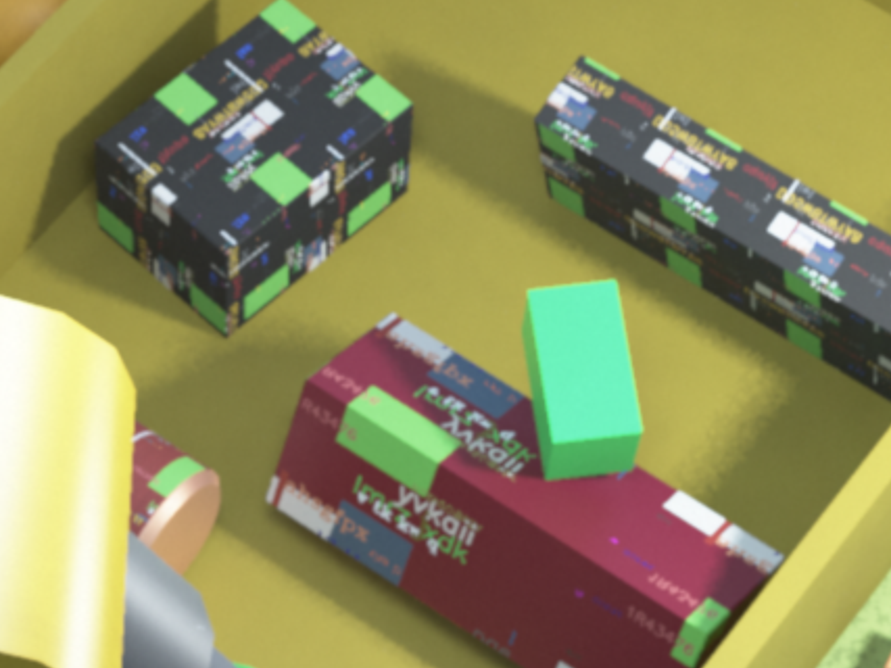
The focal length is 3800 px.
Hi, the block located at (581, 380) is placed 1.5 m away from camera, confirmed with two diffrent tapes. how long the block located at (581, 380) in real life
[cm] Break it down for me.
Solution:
Depth ≈ 150.0 cm (from the question)
Edge pixels: (565, 287), (596, 472)
Span in the image = √((596 − 565)² + (472 − 287)²) = 188 px
Actual span = depth × span in the image ÷ focal length = 150.0 × 188 ÷ 3800 = 7.4 cm
